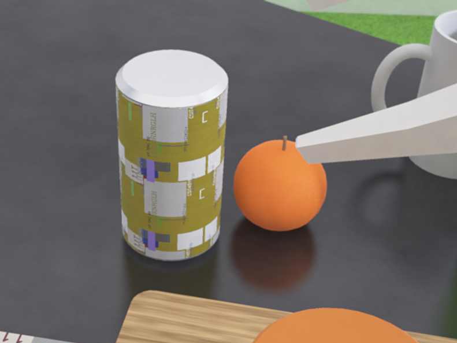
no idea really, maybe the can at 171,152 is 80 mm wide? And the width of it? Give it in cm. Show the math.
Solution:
Depth ≈ 46.2 cm
Edges: (119, 155), (223, 155)
Apparent size = 223 − 119 = 104 px
Focal length ≈ 760 px
Real size = depth × apparent size / focal length = 46.2 × 104 / 760 = 6.3 cm
